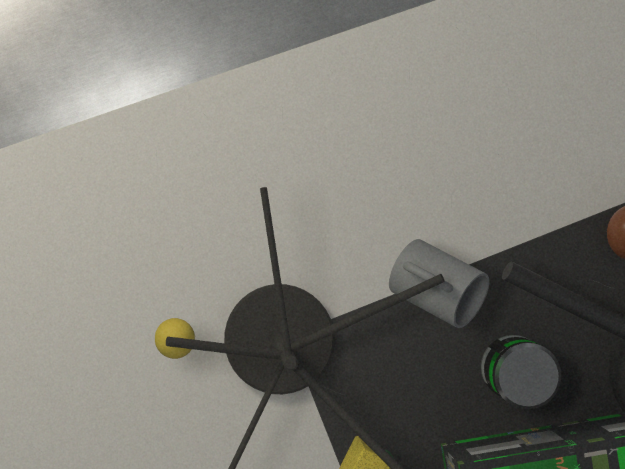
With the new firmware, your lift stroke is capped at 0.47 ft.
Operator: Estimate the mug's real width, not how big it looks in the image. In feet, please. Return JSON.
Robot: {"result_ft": 0.2}
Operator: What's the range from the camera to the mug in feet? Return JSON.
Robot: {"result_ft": 6.5}
